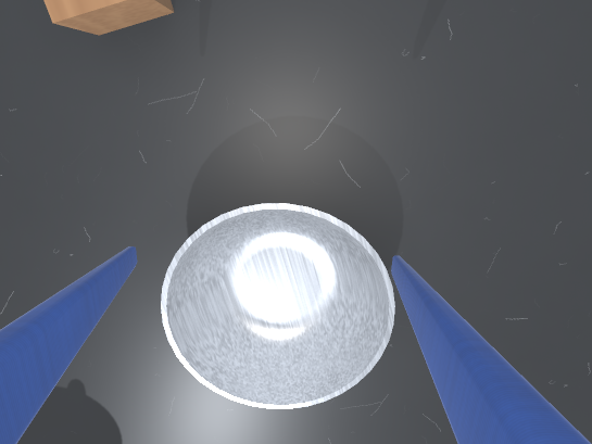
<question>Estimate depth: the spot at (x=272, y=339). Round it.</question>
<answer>25 cm</answer>
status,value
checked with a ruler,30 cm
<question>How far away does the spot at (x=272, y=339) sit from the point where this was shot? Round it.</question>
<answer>30 cm</answer>
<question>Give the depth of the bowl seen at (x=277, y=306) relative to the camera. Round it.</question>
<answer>29 cm</answer>
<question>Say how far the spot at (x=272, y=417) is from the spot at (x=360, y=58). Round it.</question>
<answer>29 cm</answer>
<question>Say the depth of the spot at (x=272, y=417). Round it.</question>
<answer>33 cm</answer>
